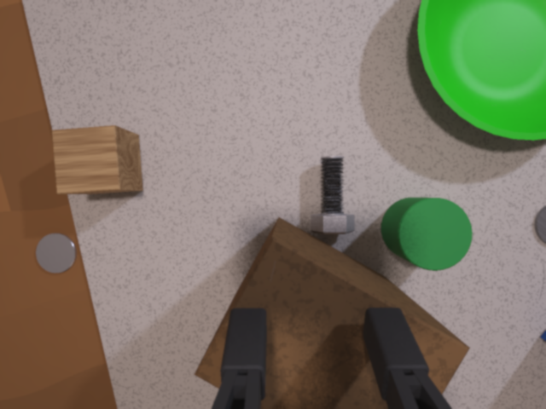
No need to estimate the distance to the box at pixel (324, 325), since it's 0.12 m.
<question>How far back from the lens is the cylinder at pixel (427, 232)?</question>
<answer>0.187 m</answer>
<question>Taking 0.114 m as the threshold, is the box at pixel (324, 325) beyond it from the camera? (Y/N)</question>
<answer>Y</answer>
